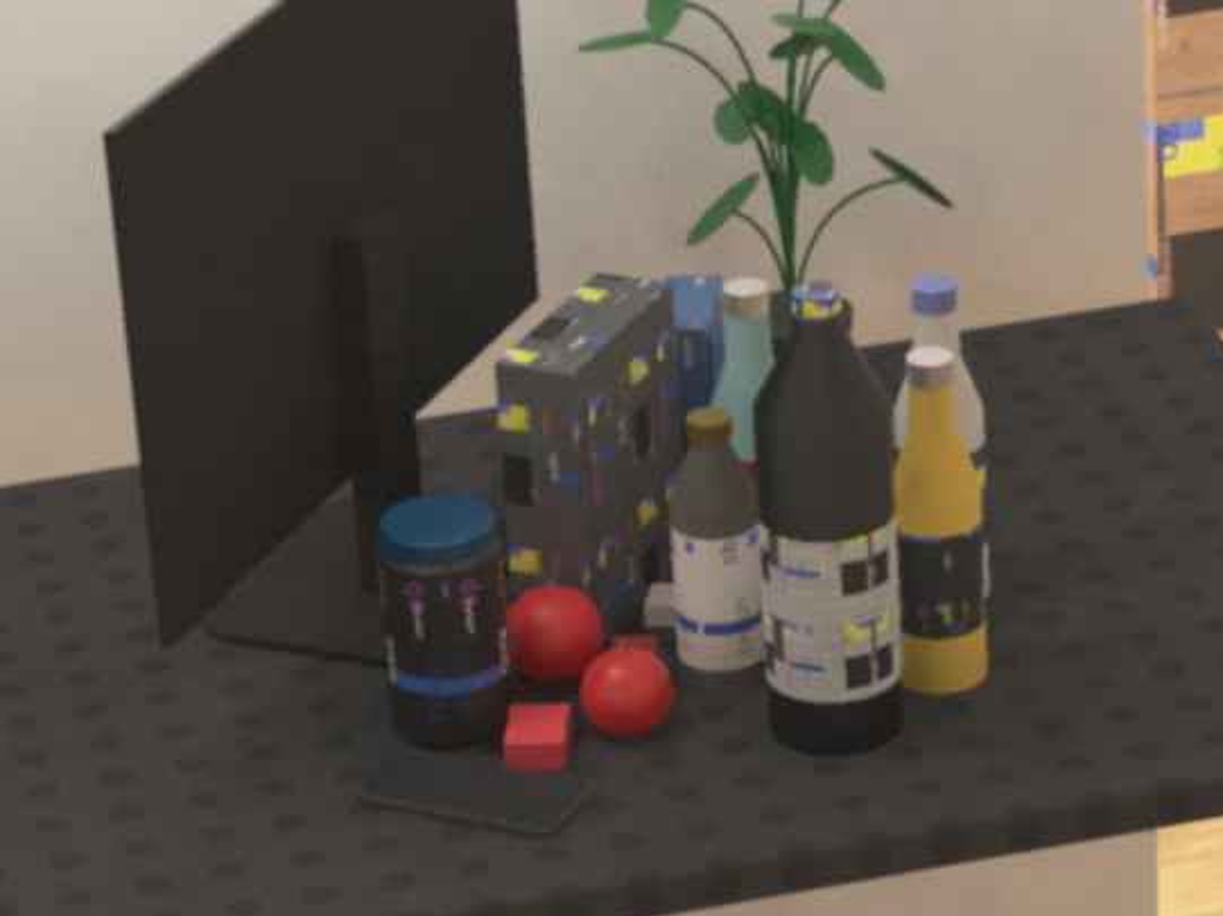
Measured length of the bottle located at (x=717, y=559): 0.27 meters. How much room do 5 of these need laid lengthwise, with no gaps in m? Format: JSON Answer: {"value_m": 1.35}
